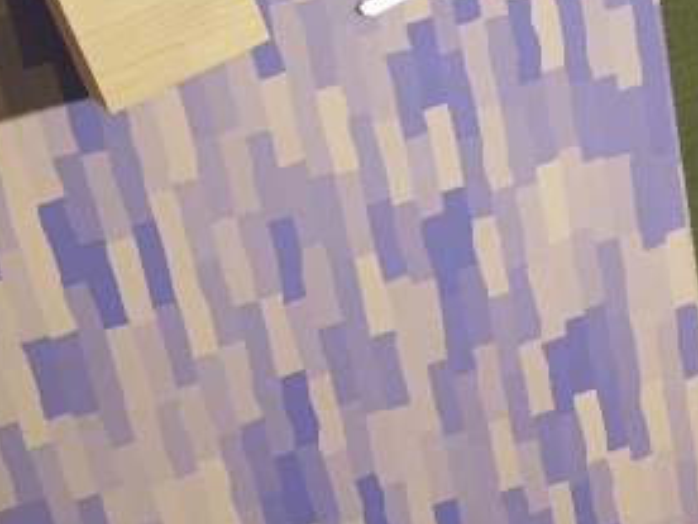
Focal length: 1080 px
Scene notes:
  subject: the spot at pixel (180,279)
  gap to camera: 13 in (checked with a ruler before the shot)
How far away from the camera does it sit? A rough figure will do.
13 in

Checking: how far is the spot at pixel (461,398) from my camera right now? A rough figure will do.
15 in

